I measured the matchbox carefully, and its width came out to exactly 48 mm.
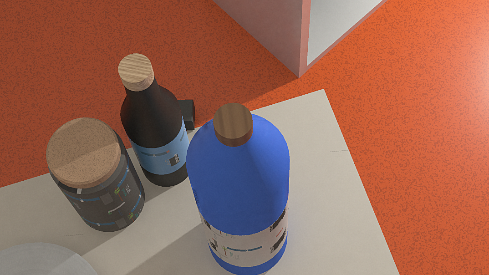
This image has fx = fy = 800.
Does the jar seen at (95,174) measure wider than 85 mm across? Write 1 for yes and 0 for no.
0
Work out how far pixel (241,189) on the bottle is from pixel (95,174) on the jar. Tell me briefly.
Around 181 mm.
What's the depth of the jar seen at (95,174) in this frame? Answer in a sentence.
It's about 755 mm away.
